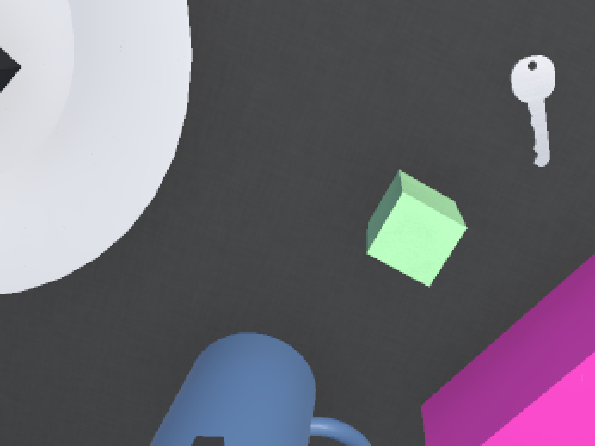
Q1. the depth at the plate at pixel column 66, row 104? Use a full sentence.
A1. The camera is 307 millimetres from the plate at pixel column 66, row 104.

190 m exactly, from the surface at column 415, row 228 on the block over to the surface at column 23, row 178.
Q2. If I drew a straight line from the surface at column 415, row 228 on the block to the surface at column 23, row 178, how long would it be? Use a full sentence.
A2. About 188 millimetres, going by the photo. Is 190 m a typo?

